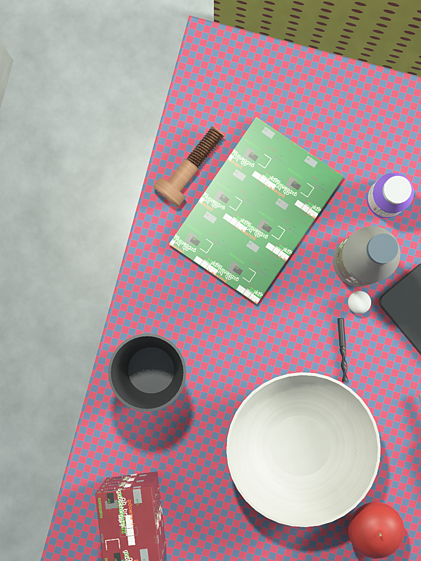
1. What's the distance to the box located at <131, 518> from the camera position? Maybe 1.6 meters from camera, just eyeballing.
1.4 meters
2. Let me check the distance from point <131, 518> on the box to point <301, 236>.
0.4 meters
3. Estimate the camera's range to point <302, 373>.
1.5 meters
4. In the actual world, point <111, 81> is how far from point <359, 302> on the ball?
0.9 meters
